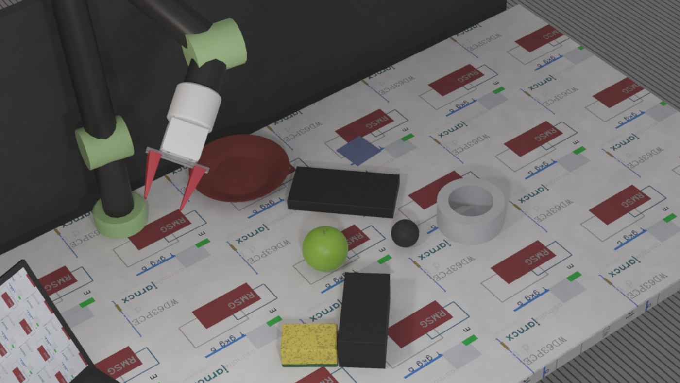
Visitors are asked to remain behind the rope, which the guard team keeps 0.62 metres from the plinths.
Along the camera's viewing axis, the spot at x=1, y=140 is 2.1 metres out.
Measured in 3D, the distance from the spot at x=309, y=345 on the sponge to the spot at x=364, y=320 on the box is 0.09 metres.
